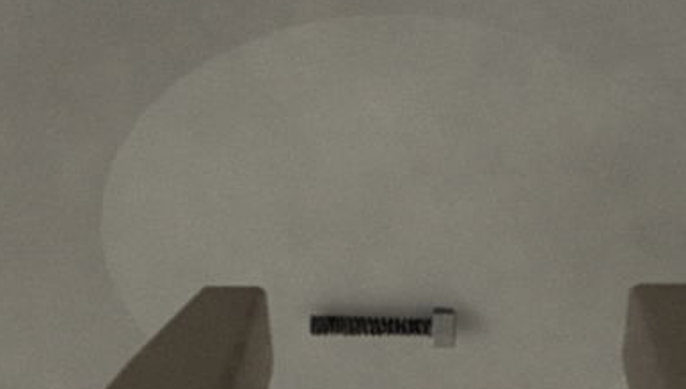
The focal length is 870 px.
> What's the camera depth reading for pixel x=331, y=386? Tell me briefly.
Roughly 22 centimetres.
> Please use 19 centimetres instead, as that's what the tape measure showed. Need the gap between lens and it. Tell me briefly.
19 centimetres.
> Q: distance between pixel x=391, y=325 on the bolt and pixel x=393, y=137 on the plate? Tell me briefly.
I get 4 centimetres.
